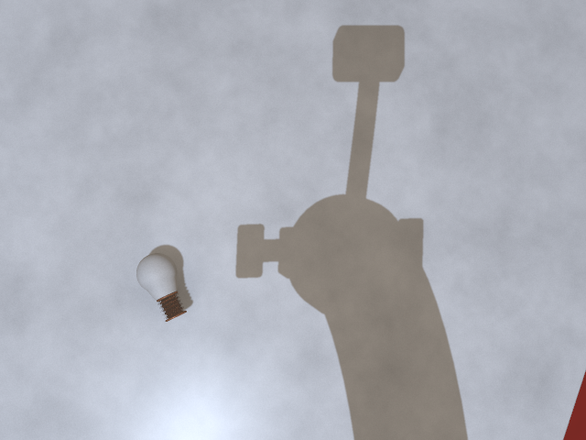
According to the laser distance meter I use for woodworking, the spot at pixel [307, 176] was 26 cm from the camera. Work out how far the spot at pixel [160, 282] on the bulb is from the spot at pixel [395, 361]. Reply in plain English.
A straight line from the spot at pixel [160, 282] on the bulb to the spot at pixel [395, 361] would be 13.5 cm long.
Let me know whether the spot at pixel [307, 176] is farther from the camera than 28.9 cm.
no
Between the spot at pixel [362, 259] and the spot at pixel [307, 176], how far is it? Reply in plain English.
The direct distance between the spot at pixel [307, 176] and the spot at pixel [362, 259] works out to 5.7 cm.
